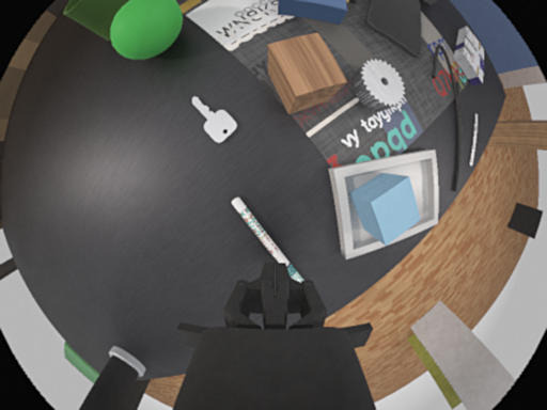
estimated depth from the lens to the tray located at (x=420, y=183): 14.4 centimetres
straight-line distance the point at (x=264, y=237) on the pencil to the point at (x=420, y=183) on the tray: 16.1 centimetres
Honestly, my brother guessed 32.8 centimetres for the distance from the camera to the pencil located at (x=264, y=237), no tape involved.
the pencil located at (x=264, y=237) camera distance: 14.8 centimetres
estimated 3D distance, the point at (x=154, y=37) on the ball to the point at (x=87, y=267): 29.9 centimetres
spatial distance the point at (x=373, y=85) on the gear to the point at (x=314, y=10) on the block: 9.1 centimetres
